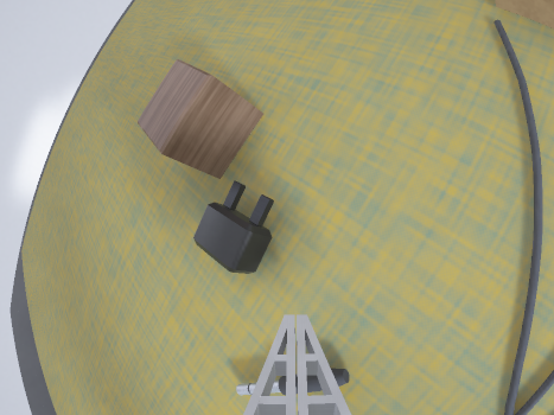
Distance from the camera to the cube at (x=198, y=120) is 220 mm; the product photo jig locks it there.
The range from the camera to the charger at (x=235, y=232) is 205 mm.
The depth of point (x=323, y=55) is 238 mm.
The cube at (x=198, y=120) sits 220 mm from the camera.
